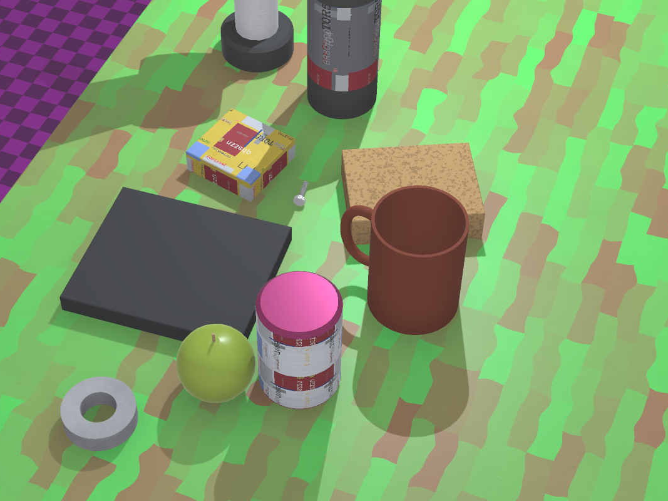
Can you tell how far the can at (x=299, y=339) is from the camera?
Its depth is about 43.6 in.
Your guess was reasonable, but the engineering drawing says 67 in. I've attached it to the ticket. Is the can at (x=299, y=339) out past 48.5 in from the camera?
Yes
